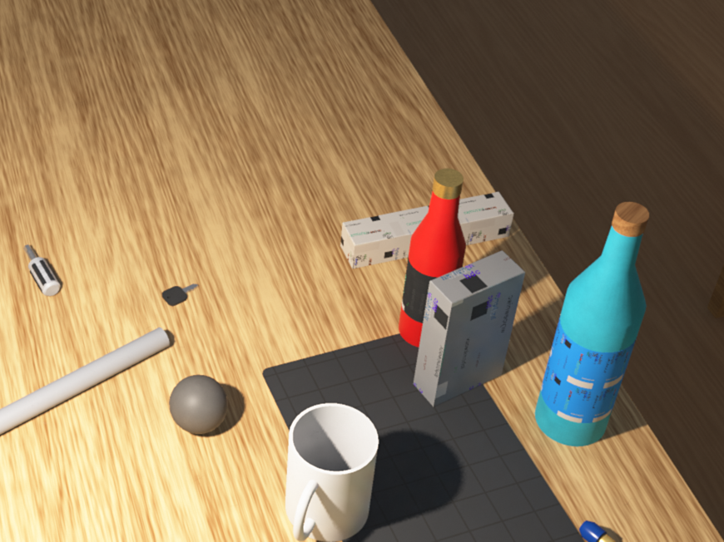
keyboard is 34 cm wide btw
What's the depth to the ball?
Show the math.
Real size ~ 6.1 cm
Opposite edges: (169, 404), (227, 404)
Size in pixels = 227 - 169 = 58 px
Focal length ~ 1250 px
Distance from the camera = focal length * real size / size in pixels = 1250 * 6.1 / 58 = 131.5 cm
